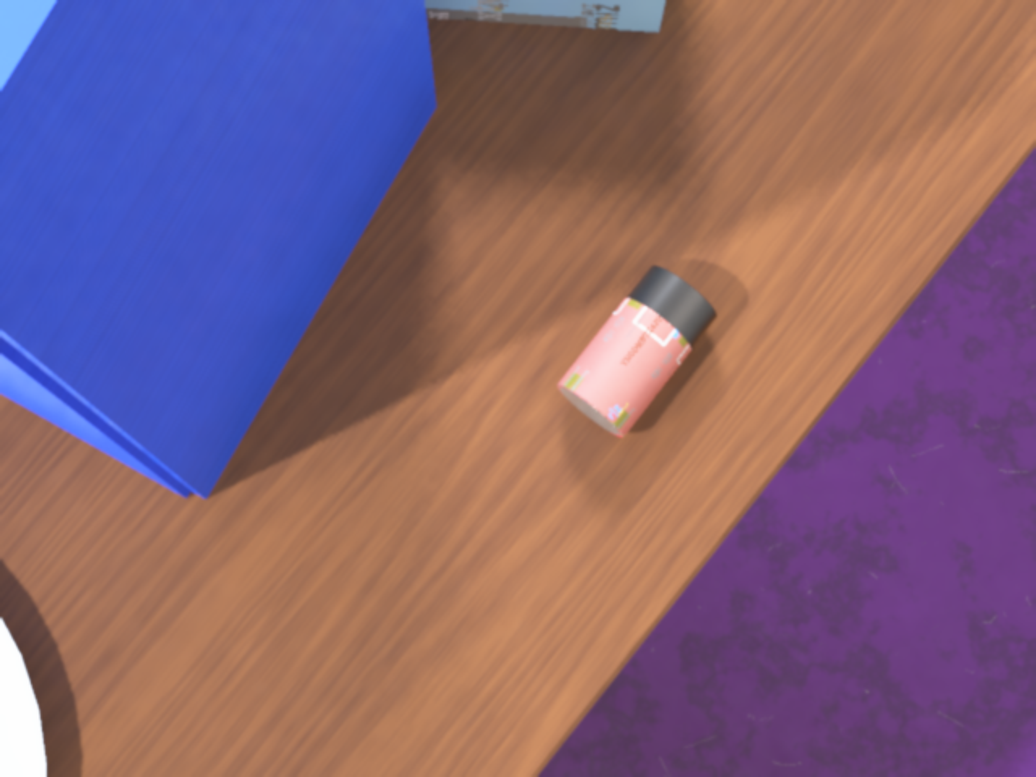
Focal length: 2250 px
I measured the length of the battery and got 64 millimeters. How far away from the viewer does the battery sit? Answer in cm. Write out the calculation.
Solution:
Physical size = 6.4 cm (given)
Opposite edges: (586, 415), (688, 285)
Size in pixels = sqrt((688 - 586)^2 + (415 - 285)^2) = 165 px
Distance from the camera = focal length * physical size / size in pixels = 2250 * 6.4 / 165 = 87.3 cm
